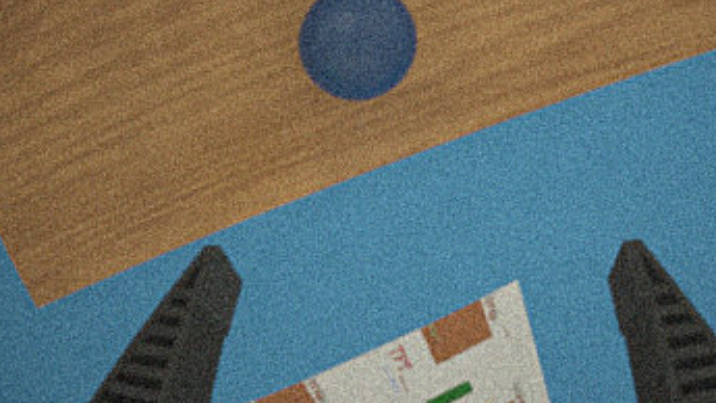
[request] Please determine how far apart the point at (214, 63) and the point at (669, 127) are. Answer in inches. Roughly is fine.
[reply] ~13 inches
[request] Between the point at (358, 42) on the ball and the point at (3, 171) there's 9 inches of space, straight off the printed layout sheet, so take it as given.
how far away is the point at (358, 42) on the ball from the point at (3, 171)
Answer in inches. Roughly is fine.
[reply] I get 9 inches.
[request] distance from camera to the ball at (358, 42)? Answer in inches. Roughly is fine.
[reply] It's 8 inches away.
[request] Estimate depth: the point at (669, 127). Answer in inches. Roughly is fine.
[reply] It's 12 inches away.
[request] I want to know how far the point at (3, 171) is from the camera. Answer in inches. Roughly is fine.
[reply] It's 9 inches away.
